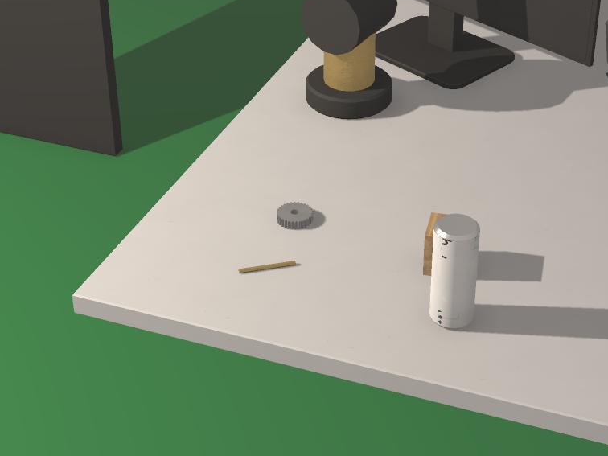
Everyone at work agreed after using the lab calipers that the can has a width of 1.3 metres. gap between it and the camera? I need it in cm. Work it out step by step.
1.3 metres can't be right, so I'll go by the picture.
Real size ≈ 5.1 cm
Edges: (432, 270), (476, 272)
Apparent size = √((476 - 432)² + (272 - 270)²) = 44 px
Focal length ≈ 1260 px
Distance = focal length · real size / apparent size = 1260 · 5.1 / 44 = 146.0 cm
